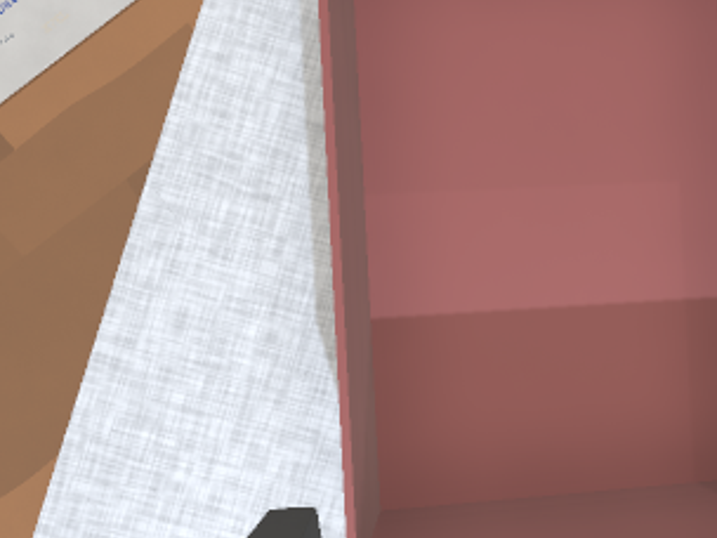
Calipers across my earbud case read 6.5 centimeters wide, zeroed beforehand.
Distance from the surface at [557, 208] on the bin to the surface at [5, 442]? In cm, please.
Estimated: 22.6 centimeters.
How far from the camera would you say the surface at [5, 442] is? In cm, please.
Roughly 39.1 centimeters from the viewpoint.
